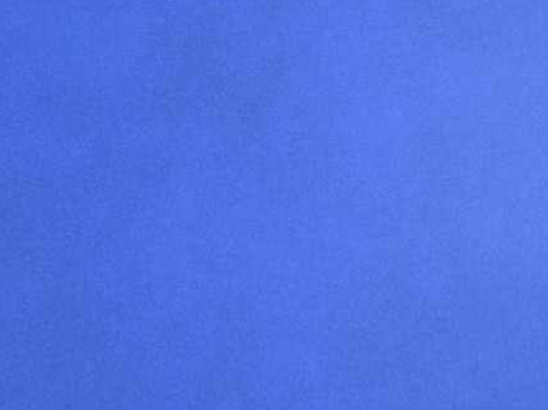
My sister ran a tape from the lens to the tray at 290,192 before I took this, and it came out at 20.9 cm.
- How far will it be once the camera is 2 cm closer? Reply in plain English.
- That comes to 18.9 cm.
